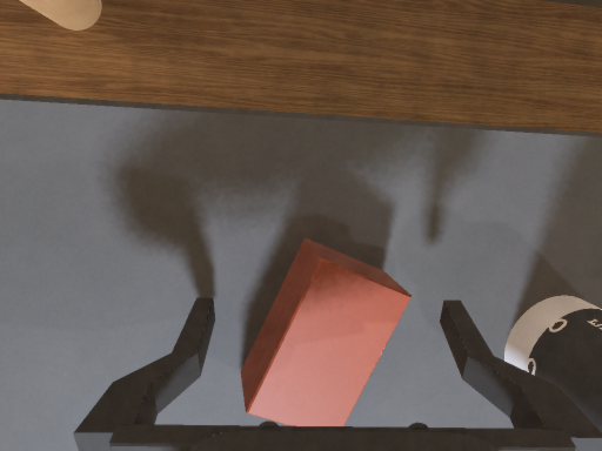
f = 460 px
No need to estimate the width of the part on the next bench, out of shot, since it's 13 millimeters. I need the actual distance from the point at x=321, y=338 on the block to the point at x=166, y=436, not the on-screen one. 64 millimeters
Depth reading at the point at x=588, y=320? 185 millimeters
